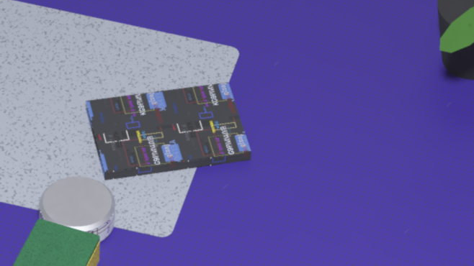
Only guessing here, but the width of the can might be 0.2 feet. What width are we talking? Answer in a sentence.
I'd say 0.3 feet.

